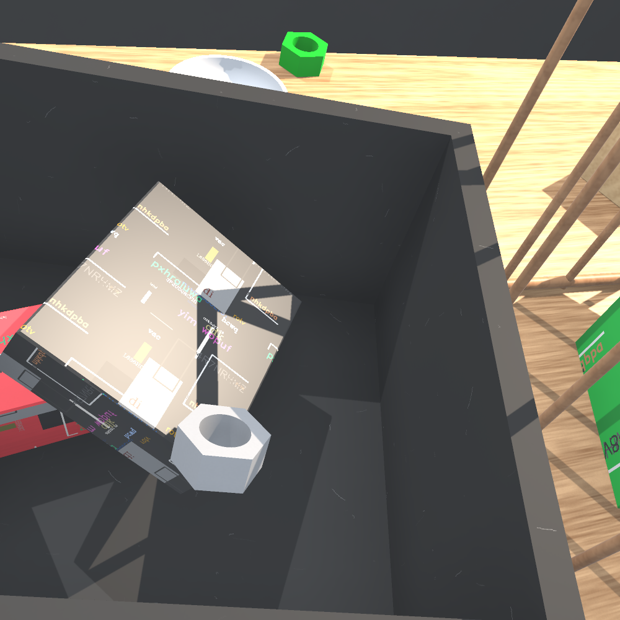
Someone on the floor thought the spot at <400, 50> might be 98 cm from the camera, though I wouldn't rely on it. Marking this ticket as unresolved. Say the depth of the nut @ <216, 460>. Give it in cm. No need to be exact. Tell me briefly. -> Roughly 18 cm from the viewpoint.
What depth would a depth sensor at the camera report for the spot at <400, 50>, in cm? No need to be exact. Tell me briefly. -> It's 80 cm away.
